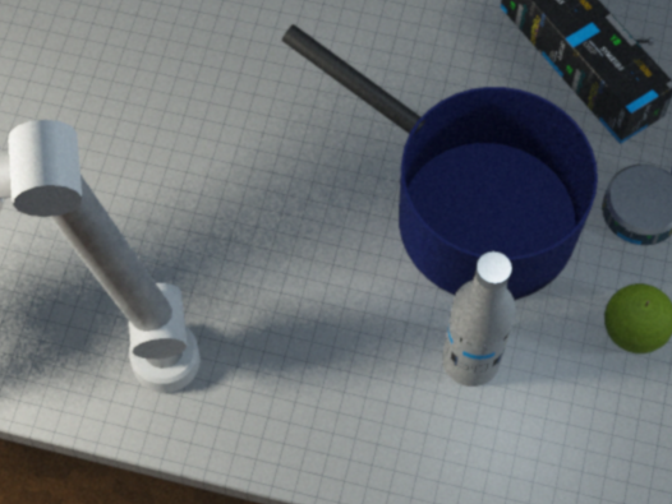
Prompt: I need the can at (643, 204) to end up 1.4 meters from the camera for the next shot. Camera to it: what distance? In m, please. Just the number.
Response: 1.66

